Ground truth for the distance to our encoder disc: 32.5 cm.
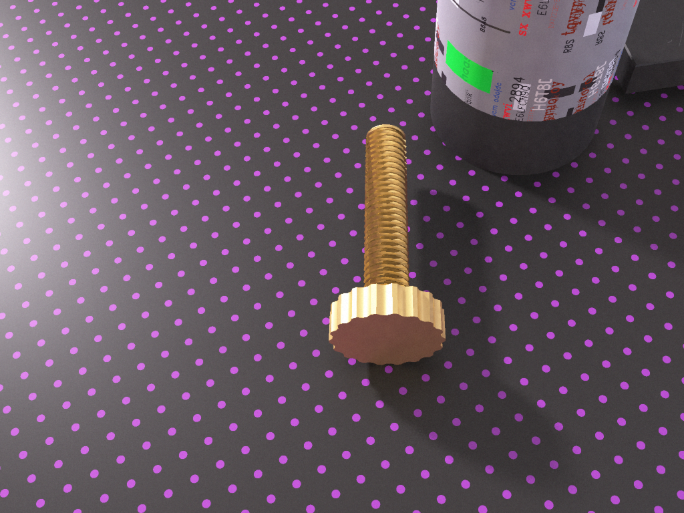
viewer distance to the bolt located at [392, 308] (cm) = 30.2
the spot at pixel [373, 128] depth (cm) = 37.3
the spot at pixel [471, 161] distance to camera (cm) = 39.7
